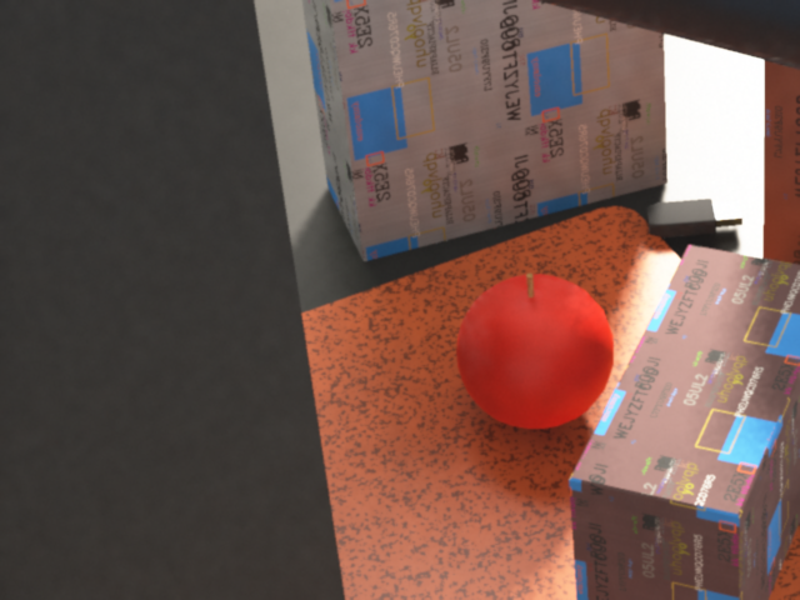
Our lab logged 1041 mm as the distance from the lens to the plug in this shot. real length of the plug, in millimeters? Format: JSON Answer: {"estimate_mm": 41}
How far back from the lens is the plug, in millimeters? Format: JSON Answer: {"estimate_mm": 1041}
